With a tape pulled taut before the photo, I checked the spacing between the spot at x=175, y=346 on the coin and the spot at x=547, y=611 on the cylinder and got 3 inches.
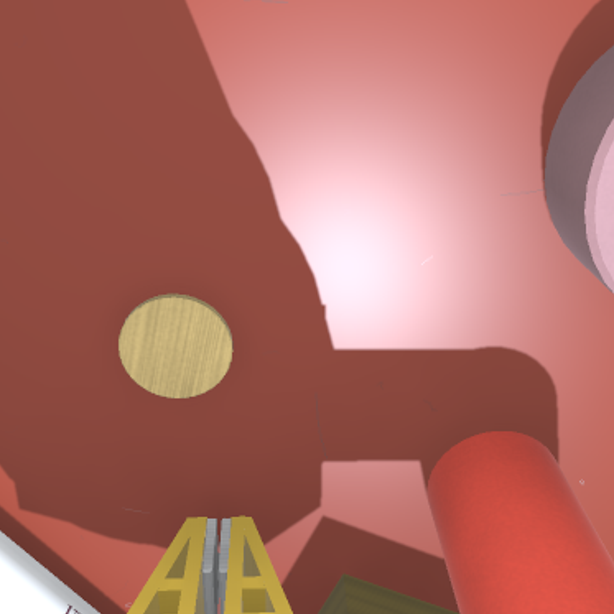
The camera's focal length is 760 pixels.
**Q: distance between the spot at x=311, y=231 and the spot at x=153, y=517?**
2.8 inches

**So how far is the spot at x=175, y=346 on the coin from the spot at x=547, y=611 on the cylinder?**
3 inches

